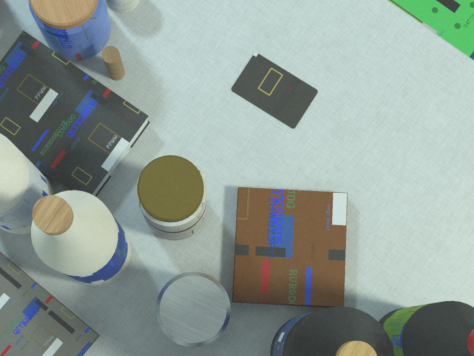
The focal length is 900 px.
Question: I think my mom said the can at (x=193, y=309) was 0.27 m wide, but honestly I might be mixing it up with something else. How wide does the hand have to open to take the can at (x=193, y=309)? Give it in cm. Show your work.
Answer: Distance ≈ 88.5 cm
Edge pixels: (156, 309), (230, 309)
Span in pixels = 230 − 156 = 74 px
Physical span = distance × span in pixels ÷ focal length = 88.5 × 74 ÷ 900 = 7.3 cm
